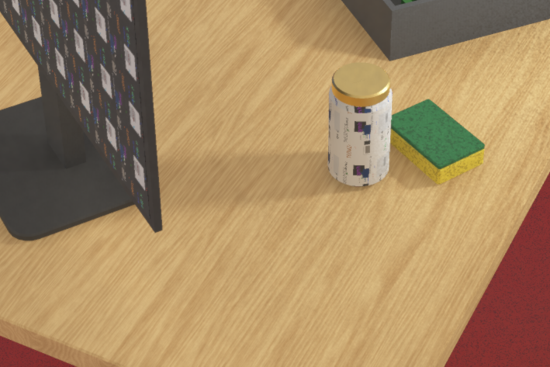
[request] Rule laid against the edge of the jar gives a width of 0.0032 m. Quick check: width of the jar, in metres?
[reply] About 0.07 m, going by the photo. Is 0.0032 m a typo?
